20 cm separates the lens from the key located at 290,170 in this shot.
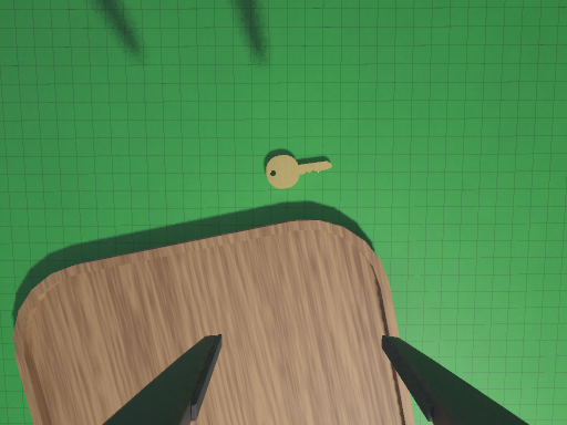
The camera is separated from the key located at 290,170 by 20 cm.
